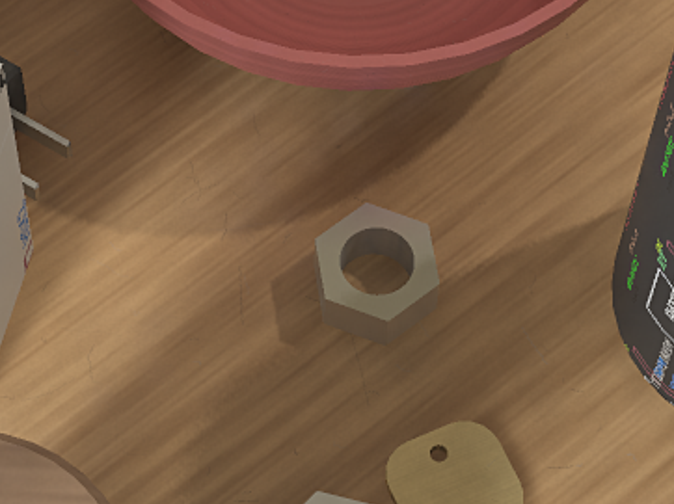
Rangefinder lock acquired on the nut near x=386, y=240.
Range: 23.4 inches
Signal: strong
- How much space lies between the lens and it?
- 23.4 inches
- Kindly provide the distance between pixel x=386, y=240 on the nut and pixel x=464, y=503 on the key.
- ~2.5 inches
